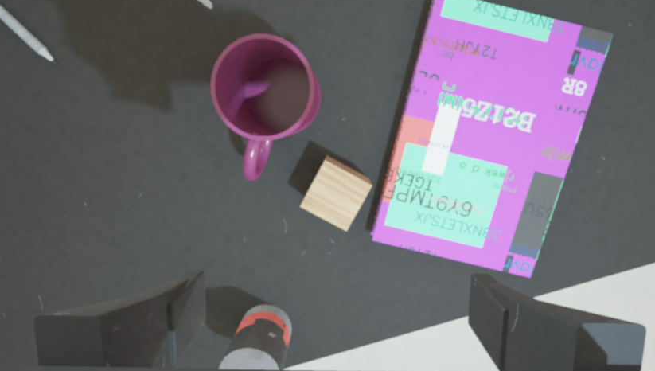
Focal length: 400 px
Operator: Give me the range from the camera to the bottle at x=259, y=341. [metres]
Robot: 0.334
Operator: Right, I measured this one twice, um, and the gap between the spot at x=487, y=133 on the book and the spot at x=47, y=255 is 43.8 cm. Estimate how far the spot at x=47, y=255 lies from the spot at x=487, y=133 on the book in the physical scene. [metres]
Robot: 0.438
